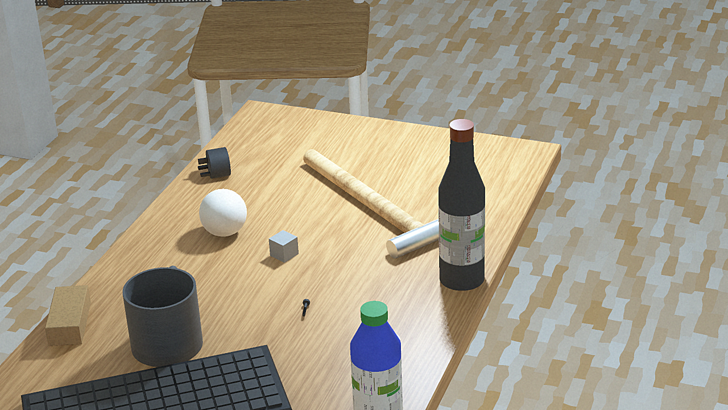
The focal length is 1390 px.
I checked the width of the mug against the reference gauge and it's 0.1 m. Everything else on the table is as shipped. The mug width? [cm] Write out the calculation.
Actual size ≈ 10.0 cm (your figure)
No estimate is needed, so the answer is 10.0 cm.
